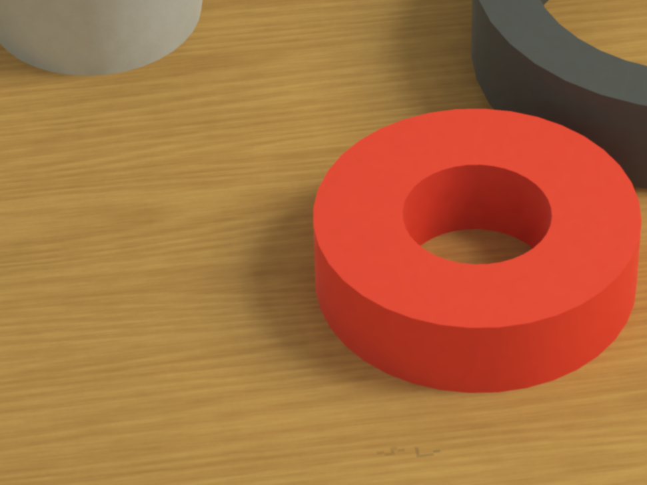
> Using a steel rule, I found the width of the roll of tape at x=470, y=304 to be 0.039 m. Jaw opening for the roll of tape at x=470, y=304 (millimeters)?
39
